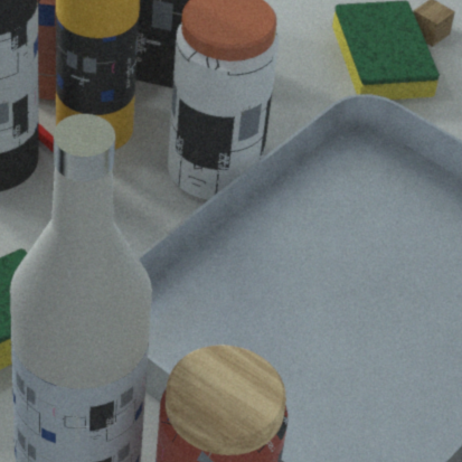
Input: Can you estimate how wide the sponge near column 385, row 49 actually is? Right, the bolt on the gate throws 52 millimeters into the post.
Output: About 69 millimeters
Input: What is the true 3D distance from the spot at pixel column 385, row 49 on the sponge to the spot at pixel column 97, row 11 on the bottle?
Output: About 277 millimeters
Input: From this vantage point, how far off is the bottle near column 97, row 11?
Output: About 1077 millimeters
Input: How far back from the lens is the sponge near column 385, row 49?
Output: About 1230 millimeters
